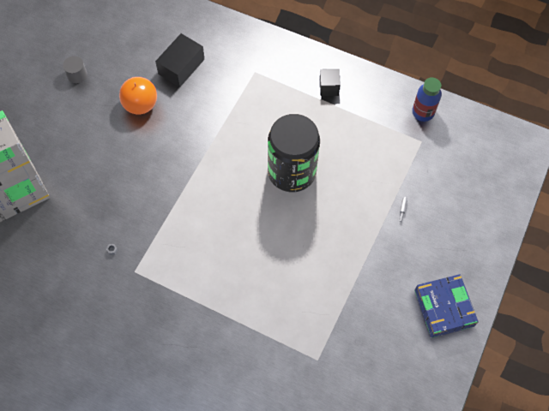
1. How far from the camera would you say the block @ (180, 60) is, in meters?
1.48 m
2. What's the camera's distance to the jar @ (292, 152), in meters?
1.3 m
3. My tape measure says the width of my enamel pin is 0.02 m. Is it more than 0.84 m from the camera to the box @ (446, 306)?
yes
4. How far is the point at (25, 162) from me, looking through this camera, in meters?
1.28 m
